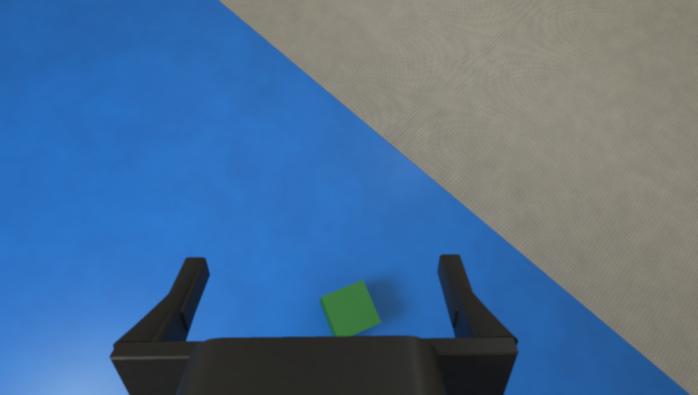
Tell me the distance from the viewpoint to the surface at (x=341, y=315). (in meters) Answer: roughly 0.41 m
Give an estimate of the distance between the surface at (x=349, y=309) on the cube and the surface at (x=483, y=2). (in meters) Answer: roughly 1.58 m
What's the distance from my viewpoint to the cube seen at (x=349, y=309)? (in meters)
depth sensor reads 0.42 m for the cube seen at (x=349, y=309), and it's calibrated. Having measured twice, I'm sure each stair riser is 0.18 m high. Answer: 0.42 m
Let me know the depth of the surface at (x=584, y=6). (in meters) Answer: roughly 1.68 m
